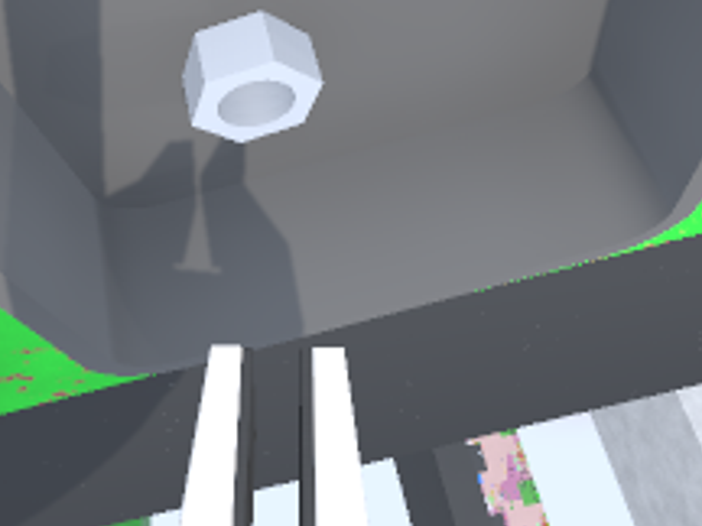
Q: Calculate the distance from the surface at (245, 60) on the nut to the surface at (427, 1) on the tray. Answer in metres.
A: I get 0.044 metres.
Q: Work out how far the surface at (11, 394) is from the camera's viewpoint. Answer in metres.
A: Roughly 0.352 metres from the viewpoint.
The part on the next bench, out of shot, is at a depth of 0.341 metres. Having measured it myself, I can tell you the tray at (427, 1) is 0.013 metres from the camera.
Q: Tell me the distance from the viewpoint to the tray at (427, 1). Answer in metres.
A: About 0.179 metres, going by the photo. Is 0.013 metres a typo?
